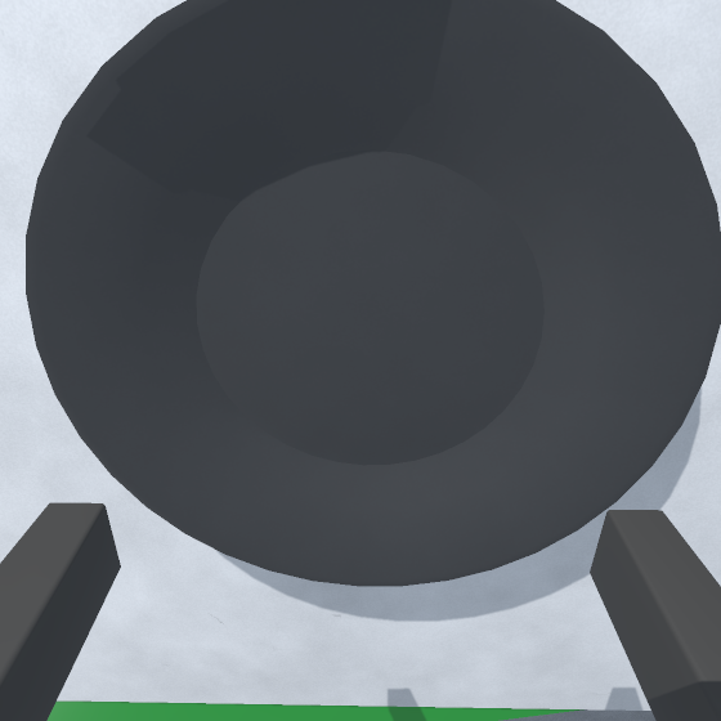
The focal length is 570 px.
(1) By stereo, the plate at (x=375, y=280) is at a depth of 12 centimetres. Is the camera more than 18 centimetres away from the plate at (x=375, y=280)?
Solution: No
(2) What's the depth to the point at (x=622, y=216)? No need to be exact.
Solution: 10 centimetres
